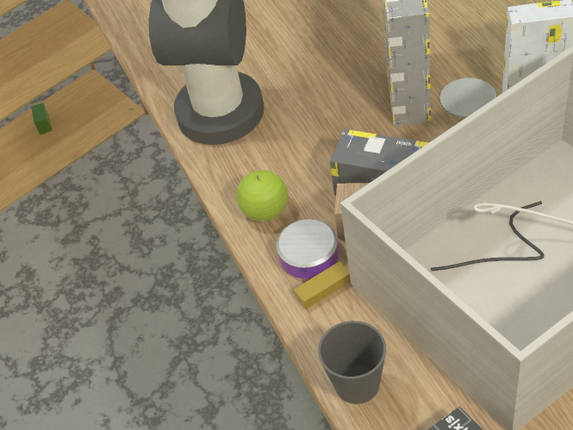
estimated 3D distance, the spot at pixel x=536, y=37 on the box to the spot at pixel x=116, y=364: 1407 mm
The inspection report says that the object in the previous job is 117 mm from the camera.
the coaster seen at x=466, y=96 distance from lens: 1496 mm
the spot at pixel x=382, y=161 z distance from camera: 1337 mm
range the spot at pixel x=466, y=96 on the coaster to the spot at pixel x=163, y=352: 1173 mm
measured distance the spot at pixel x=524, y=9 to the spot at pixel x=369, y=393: 590 mm
